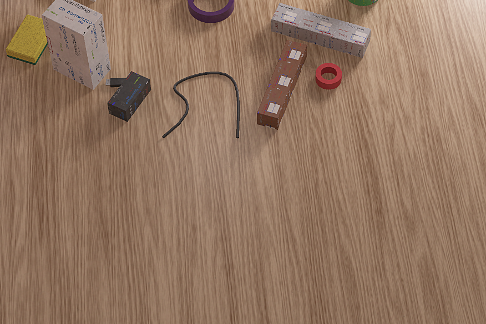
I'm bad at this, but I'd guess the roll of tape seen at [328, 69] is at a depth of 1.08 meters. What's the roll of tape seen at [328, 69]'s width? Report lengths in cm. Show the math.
Depth ≈ 255.5 cm
Edge pixels: (315, 76), (341, 76)
Size in the image = 341 - 315 = 26 px
Focal length ≈ 1310 px
Physical size = depth · size in the image / focal length = 255.5 · 26 / 1310 = 5.1 cm
